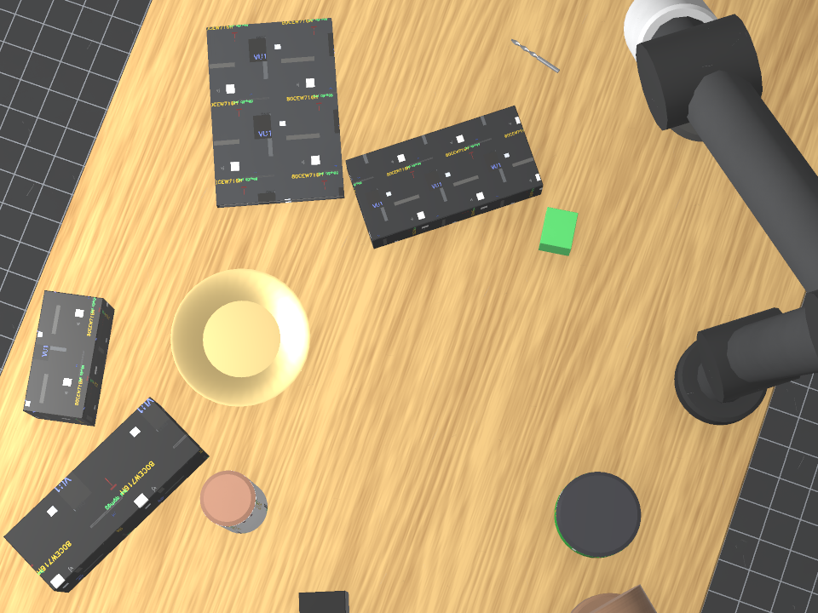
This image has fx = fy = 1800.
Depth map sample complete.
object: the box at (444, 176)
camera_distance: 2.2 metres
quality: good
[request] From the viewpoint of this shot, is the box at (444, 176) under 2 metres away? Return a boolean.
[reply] False
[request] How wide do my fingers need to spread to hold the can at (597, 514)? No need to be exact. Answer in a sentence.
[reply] For the can at (597, 514), the width is 0.1 metres.
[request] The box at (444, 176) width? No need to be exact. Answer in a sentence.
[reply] Width-wise, the box at (444, 176) comes in at 0.1 metres.
